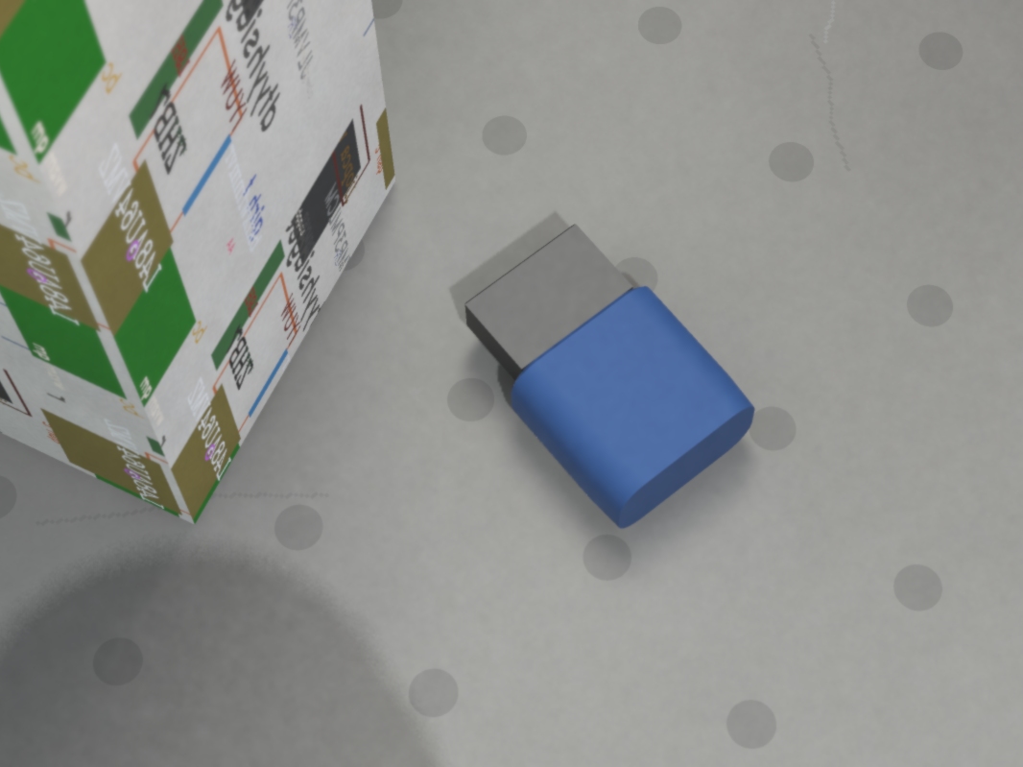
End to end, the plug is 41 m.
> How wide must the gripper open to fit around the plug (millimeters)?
Around 27 millimeters.
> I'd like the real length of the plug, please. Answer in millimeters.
That 41 m doesn't fit this picture. I'd estimate 41 millimeters.
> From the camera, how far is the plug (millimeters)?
Around 334 millimeters.
